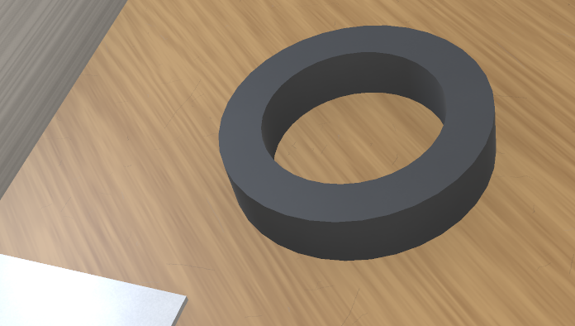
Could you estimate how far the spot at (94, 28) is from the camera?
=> around 446 millimetres
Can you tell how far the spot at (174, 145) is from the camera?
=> around 385 millimetres
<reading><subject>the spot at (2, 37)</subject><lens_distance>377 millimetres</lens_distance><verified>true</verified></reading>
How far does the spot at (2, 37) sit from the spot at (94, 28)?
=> around 75 millimetres
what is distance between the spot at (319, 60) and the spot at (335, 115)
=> around 26 millimetres
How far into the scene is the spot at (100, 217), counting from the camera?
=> around 363 millimetres
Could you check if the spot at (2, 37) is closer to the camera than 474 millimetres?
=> yes
